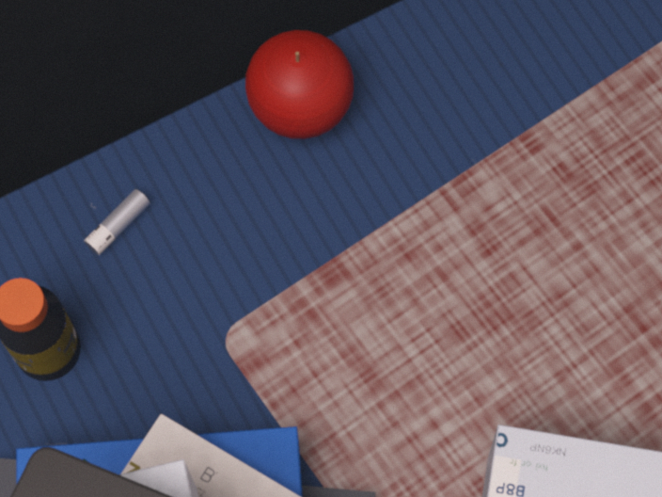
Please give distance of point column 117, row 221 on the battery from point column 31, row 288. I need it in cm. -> 11.8 centimetres.
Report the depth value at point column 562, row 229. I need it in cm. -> 106.3 centimetres.
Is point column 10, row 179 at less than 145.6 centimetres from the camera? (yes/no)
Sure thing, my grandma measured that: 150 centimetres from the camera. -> No.
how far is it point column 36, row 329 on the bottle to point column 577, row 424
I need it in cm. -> 36.6 centimetres.
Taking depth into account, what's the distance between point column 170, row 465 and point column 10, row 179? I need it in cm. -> 66.1 centimetres.
